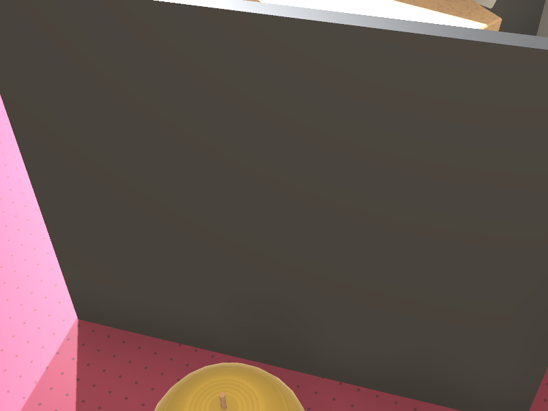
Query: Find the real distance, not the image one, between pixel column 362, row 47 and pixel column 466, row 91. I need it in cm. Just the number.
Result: 4
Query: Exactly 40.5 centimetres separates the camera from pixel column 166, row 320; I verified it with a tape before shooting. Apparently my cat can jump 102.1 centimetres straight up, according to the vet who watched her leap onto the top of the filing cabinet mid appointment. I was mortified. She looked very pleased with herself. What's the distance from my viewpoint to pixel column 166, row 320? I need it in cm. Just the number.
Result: 40.5
